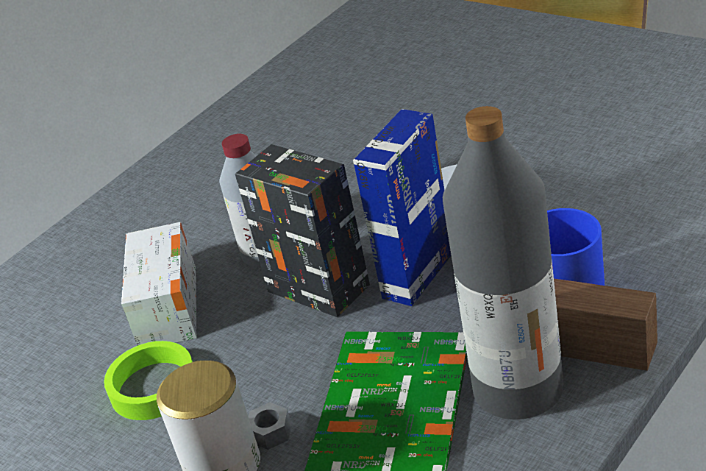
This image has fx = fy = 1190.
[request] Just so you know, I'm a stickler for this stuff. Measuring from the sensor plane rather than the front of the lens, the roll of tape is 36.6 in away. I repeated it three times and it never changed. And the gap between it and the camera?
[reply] 36.6 in.
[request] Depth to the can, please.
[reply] 30.3 in.
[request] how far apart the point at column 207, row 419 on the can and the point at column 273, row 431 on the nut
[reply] 3 in.
